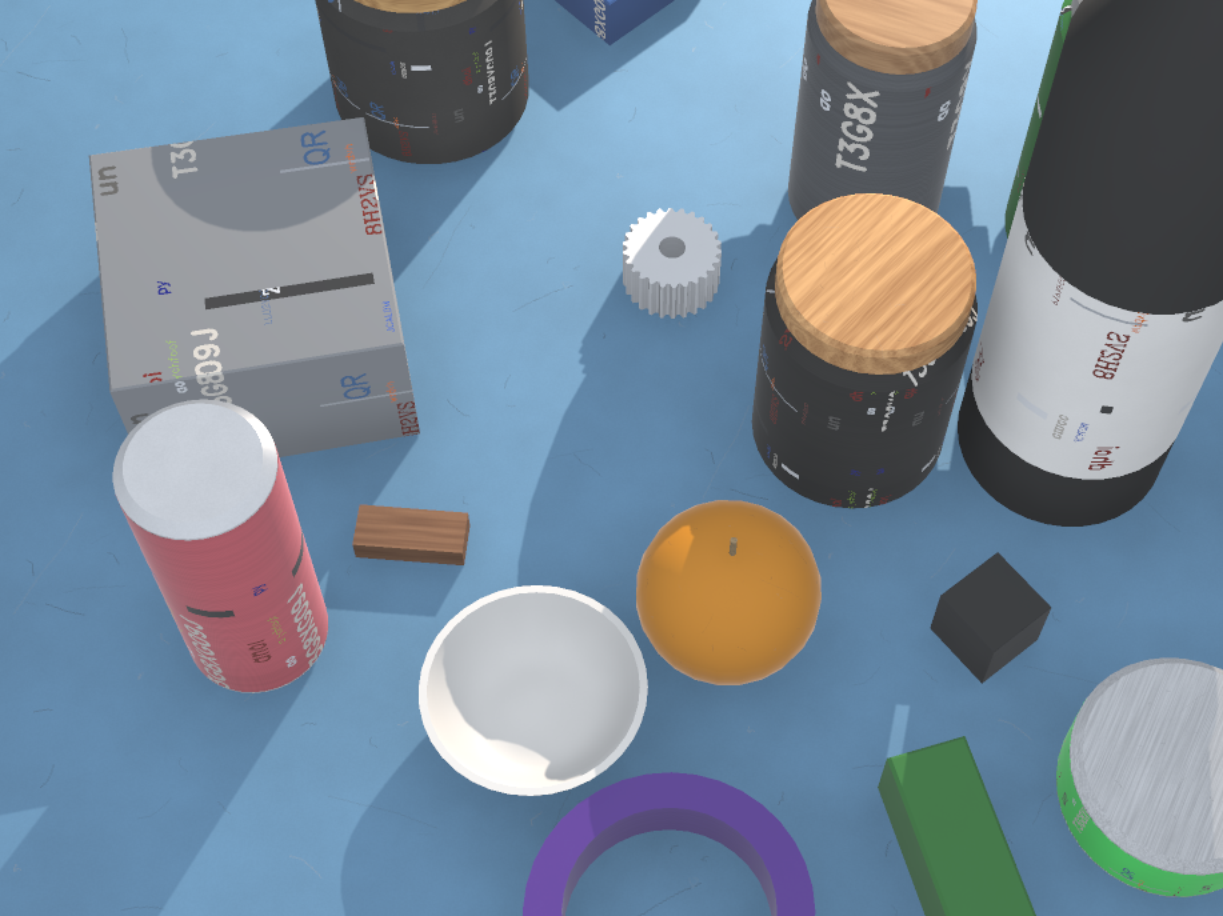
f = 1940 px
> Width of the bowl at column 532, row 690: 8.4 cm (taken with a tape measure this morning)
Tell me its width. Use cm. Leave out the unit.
8.4
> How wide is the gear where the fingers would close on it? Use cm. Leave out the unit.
4
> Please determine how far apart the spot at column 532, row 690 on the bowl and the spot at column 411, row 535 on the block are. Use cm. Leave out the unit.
8
